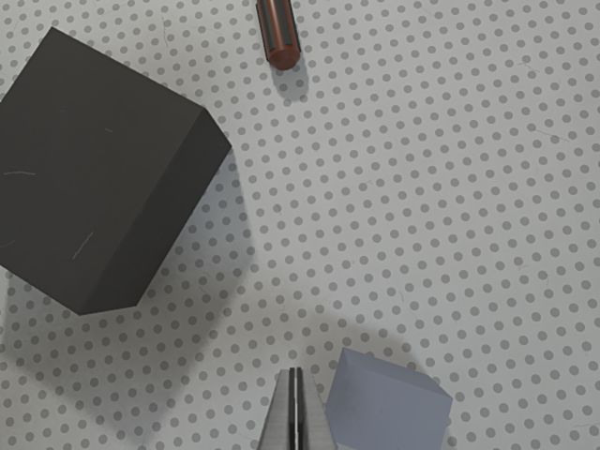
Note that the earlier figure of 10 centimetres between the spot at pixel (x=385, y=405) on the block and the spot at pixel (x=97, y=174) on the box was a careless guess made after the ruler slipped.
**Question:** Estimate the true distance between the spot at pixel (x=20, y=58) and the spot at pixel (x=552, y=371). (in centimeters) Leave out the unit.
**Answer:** 29.8

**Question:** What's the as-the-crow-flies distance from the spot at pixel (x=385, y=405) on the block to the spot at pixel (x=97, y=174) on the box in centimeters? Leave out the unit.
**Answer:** 13.5

